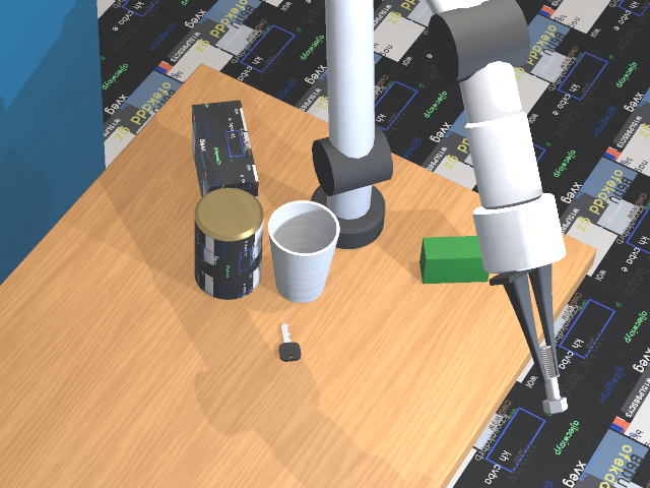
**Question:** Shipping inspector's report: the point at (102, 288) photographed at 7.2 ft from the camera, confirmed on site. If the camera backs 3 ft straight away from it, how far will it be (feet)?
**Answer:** 10.2 ft.

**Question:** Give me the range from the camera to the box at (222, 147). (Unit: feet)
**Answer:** About 7.3 ft.

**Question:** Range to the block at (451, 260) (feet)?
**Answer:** About 7.2 ft.

